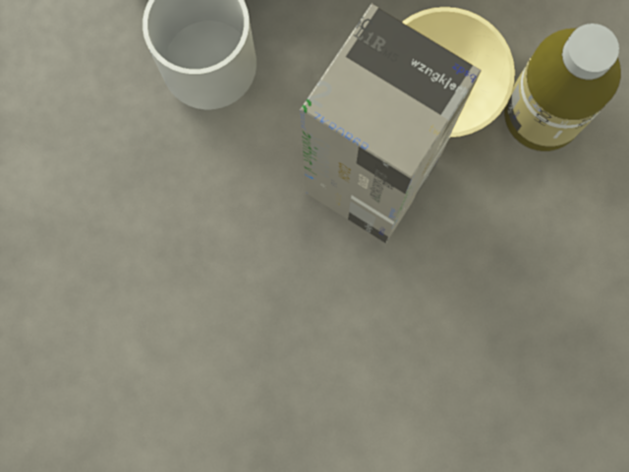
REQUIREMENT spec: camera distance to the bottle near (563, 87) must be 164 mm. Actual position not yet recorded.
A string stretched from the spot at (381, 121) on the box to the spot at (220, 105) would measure 230 mm.
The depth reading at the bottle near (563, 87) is 591 mm.
